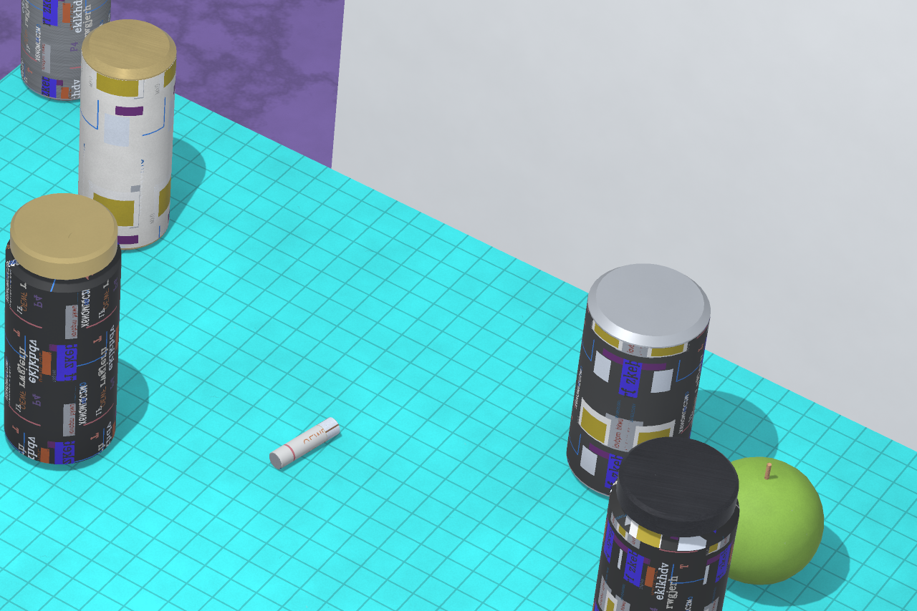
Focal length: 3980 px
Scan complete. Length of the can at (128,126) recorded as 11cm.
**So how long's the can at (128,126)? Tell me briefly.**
From what you told me, 11cm.

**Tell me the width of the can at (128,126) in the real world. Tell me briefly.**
4cm wide.

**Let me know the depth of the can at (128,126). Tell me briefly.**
The depth is 176cm.

